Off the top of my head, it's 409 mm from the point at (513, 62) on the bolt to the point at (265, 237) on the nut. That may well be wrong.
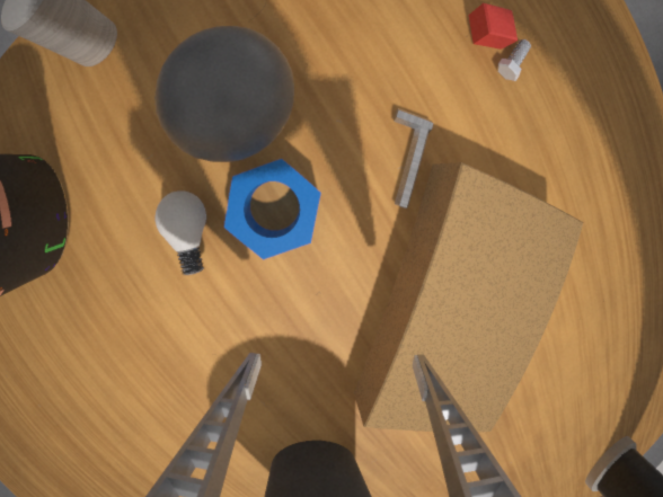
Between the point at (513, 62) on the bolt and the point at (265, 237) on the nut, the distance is 161 mm.
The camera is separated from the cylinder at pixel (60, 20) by 80 mm.
